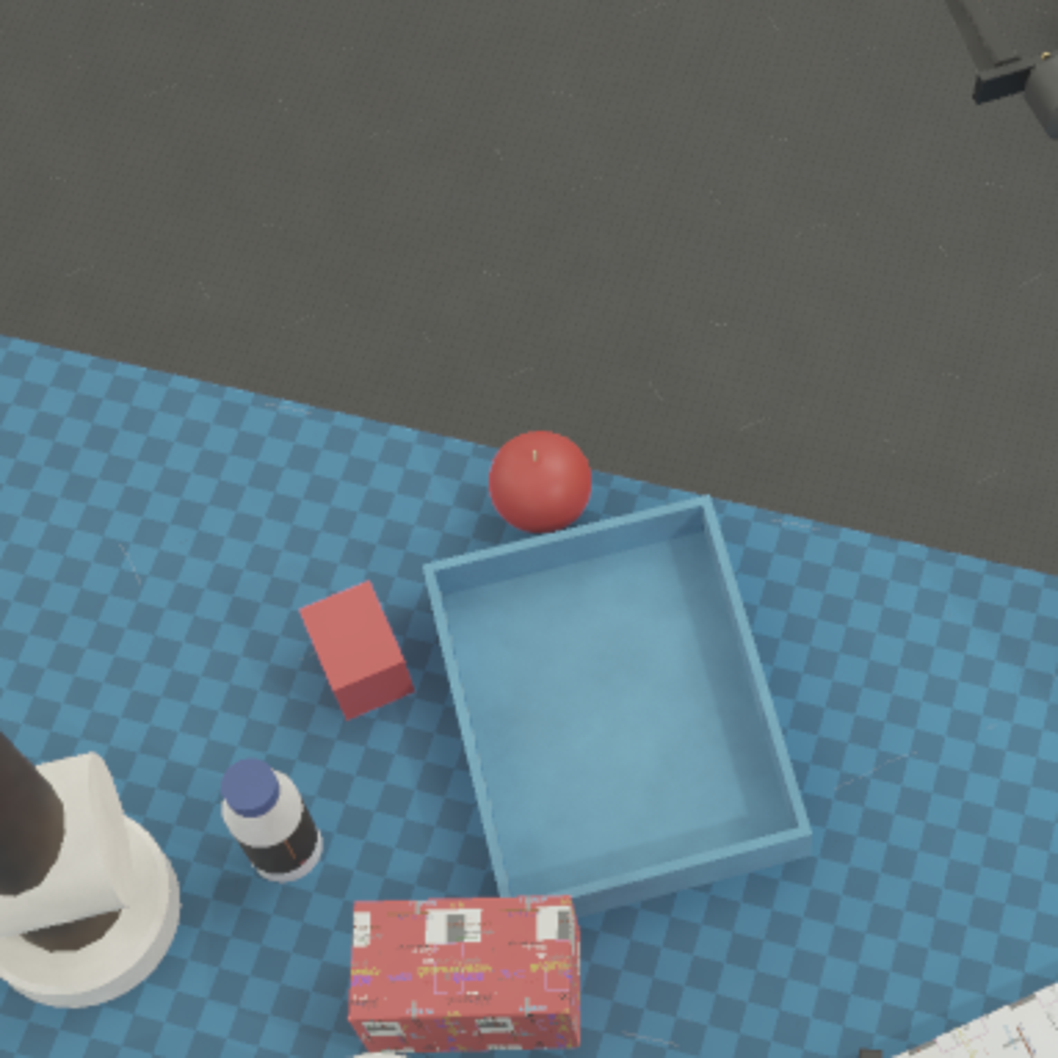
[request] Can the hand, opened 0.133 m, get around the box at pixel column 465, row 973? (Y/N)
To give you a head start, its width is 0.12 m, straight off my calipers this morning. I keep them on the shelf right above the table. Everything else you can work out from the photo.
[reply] Y
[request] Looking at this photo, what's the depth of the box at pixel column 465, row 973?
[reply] around 1.166 m
